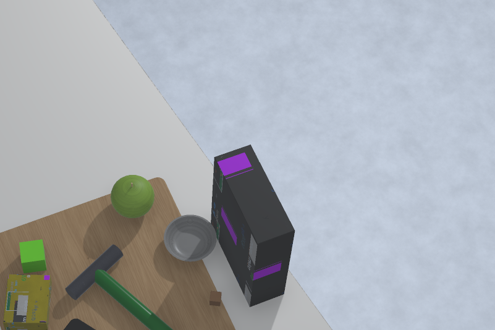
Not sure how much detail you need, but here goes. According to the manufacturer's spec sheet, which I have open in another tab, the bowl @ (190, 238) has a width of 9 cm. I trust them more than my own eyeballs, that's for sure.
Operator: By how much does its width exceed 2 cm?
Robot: 7 cm
